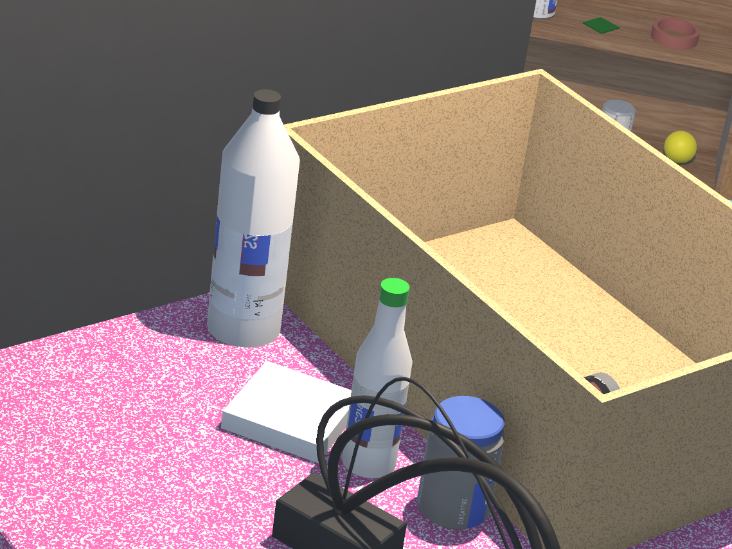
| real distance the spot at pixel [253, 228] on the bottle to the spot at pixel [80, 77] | 42 centimeters |
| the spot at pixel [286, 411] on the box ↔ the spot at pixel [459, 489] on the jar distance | 24 centimeters |
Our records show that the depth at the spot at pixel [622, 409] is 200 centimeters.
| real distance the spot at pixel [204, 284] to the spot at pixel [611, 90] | 153 centimeters |
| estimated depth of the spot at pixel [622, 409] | 200 centimeters |
